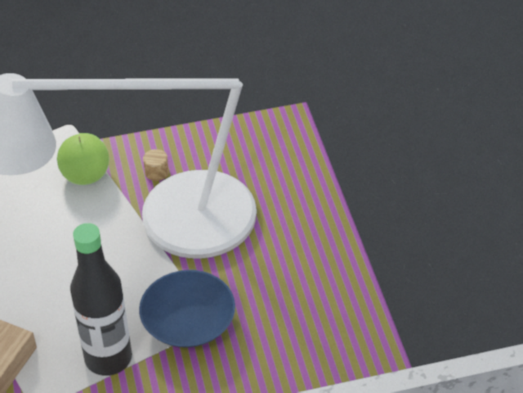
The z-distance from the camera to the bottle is 5 ft.
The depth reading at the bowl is 5 ft.
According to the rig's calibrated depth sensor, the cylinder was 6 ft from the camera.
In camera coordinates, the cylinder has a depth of 6 ft.
